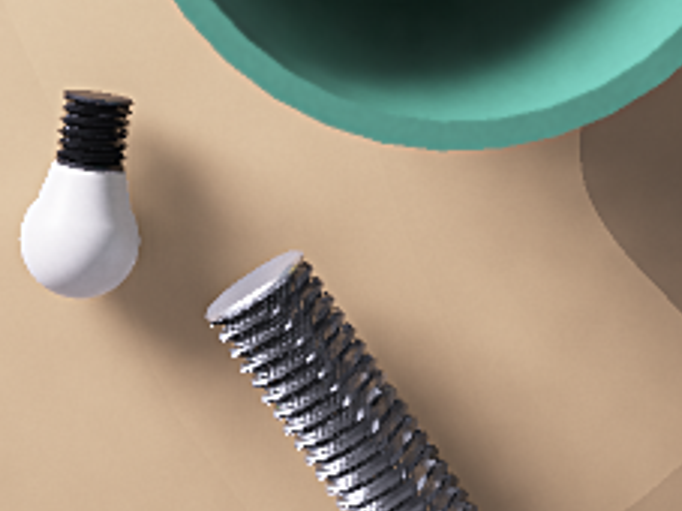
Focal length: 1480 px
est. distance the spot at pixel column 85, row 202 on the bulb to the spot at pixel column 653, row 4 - 11 cm.
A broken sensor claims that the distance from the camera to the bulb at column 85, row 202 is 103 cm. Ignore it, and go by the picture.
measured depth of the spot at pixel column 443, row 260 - 26 cm.
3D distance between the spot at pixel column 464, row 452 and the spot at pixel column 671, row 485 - 4 cm.
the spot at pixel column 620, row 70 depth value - 15 cm.
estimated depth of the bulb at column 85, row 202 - 24 cm.
